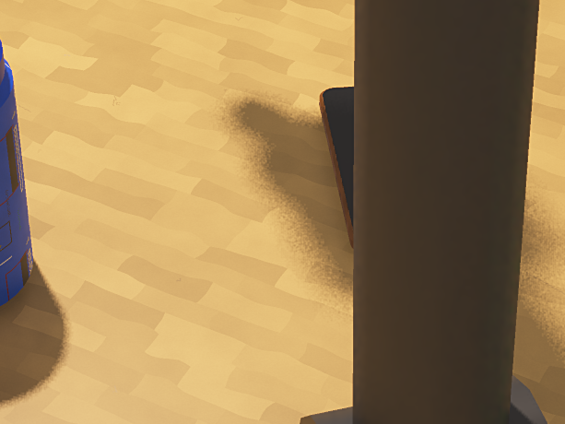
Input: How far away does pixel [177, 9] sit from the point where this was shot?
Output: 1.087 m.
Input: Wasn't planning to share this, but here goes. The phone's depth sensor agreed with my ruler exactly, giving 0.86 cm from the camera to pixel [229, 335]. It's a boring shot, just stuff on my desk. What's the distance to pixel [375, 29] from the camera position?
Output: 0.505 m.
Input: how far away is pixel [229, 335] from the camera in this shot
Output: 0.86 cm can't be right. It looks like about 0.858 m.
